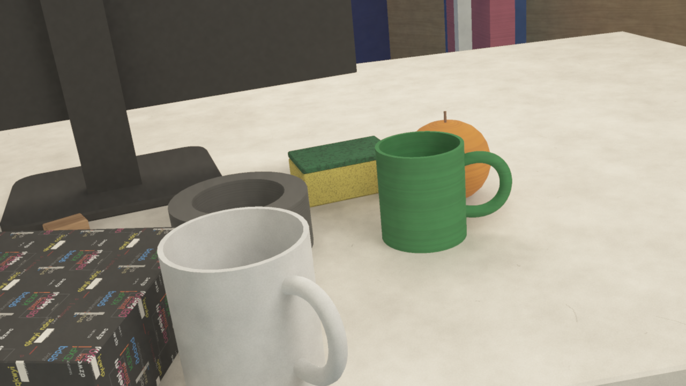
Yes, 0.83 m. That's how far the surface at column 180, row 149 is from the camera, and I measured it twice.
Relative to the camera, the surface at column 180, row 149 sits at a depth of 0.83 m.
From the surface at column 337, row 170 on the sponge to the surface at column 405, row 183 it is 0.134 m.
